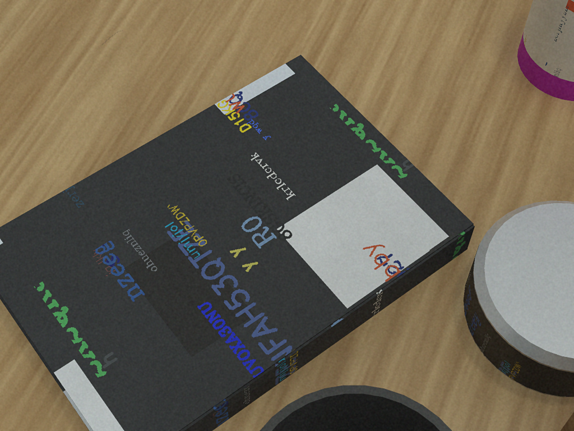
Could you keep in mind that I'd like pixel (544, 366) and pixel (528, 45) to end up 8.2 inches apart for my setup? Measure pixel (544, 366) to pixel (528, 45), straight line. About 7.4 inches.
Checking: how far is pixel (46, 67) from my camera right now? About 20.5 inches.
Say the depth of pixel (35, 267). About 16.8 inches.
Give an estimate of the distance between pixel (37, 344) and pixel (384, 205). About 6.6 inches.
